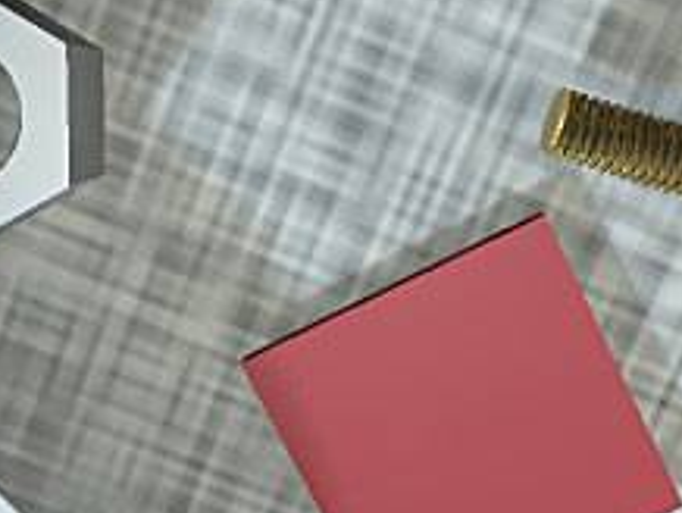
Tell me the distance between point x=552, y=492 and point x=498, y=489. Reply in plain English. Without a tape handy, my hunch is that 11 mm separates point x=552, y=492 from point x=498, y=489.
Estimated: 10 mm.
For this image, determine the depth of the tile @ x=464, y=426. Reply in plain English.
Approximately 168 mm.
